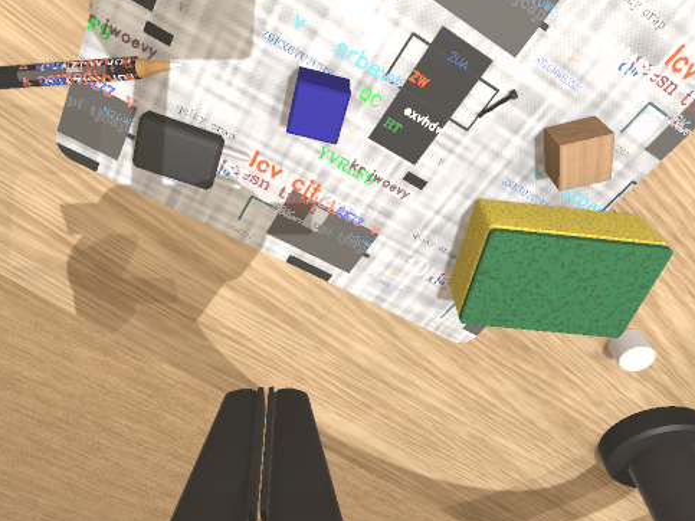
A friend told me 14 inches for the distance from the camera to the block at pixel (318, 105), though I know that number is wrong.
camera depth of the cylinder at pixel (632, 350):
15 inches.
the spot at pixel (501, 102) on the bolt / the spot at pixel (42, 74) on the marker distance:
9 inches.
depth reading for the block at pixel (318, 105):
10 inches.
